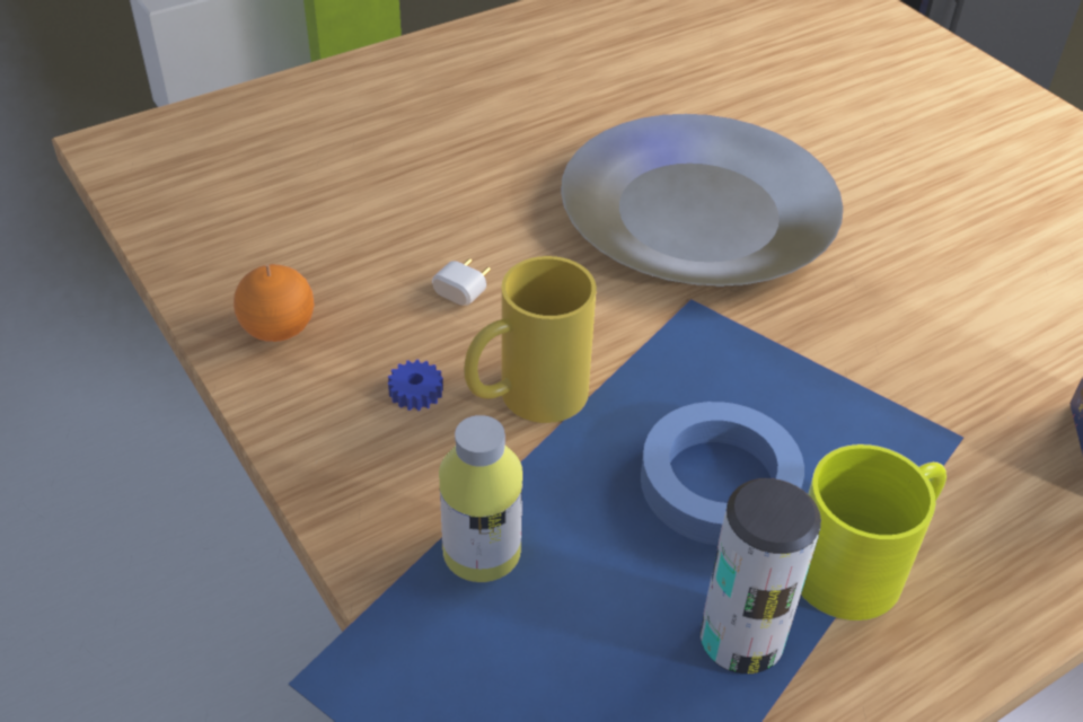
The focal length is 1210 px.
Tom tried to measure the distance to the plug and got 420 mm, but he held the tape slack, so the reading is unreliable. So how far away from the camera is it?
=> 981 mm
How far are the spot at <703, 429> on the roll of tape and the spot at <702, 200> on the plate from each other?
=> 291 mm
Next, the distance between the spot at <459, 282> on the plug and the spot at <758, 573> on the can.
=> 399 mm
